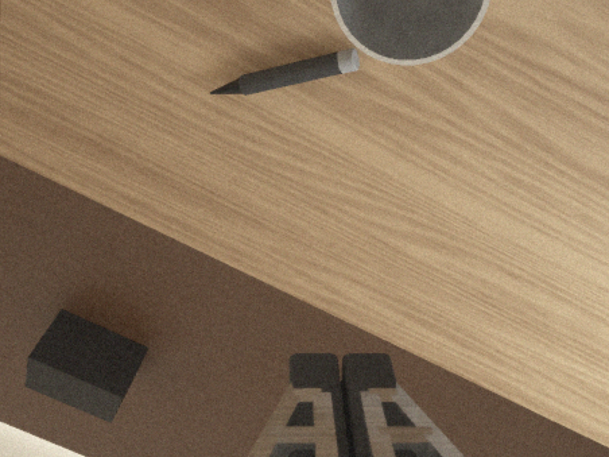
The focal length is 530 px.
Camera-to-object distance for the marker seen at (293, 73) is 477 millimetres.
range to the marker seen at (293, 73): 477 millimetres
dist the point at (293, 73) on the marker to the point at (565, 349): 499 millimetres
